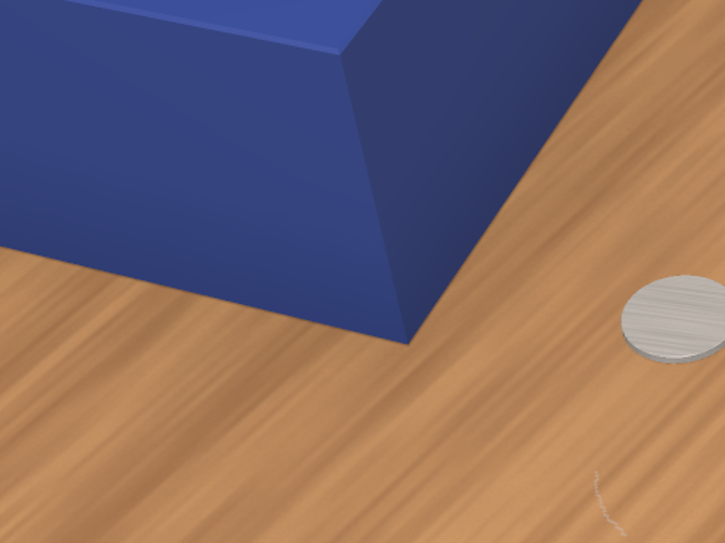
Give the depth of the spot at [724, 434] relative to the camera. The depth of the spot at [724, 434] is 55.7 cm.
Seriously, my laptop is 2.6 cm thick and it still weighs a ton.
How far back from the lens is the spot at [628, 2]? The spot at [628, 2] is at a depth of 65.5 cm.
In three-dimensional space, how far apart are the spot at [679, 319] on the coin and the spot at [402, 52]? Measured in 3D, the distance from the spot at [679, 319] on the coin to the spot at [402, 52] is 8 cm.
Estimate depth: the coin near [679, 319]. The distance from the camera to the coin near [679, 319] is 58 cm.
